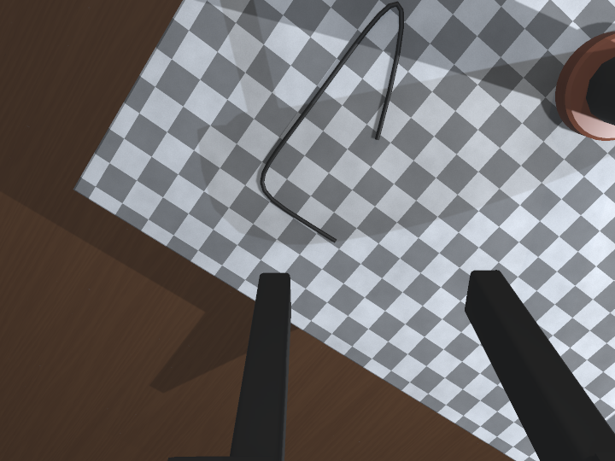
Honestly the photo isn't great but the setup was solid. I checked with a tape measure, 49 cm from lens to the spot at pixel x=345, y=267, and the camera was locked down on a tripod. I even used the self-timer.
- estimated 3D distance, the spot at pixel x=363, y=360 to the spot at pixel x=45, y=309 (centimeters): 115.2
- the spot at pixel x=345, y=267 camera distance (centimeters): 49
